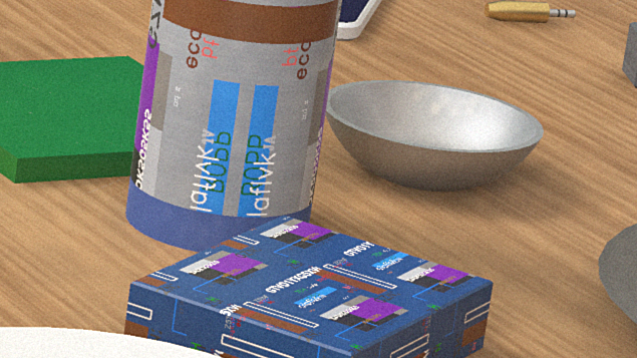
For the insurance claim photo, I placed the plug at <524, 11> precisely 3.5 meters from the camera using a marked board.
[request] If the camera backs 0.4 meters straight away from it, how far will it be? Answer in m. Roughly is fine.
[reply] 3.9
